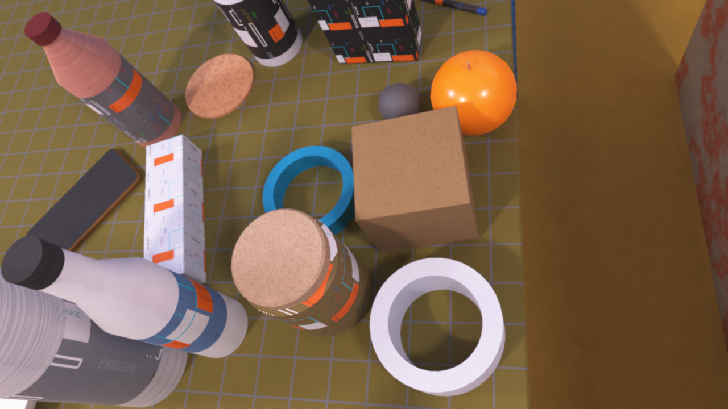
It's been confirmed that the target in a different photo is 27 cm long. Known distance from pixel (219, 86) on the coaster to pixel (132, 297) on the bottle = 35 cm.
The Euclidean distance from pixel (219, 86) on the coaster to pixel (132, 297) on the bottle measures 35 cm.
